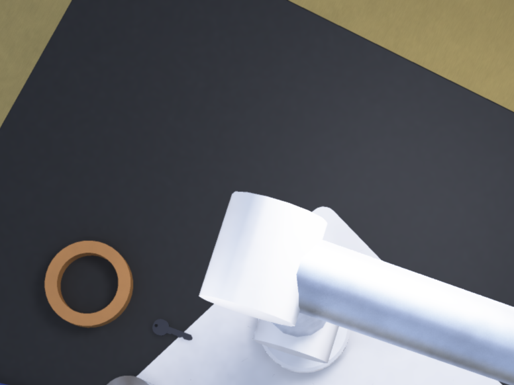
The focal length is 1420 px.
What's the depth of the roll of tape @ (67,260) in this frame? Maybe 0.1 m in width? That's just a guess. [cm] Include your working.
True span ≈ 10.9 cm
Edge pixels: (57, 253), (119, 315)
Apparent span = √((119 - 57)² + (315 - 253)²) = 88 px
Depth = focal length × true span / apparent span = 1420 × 10.9 / 88 = 175.9 cm
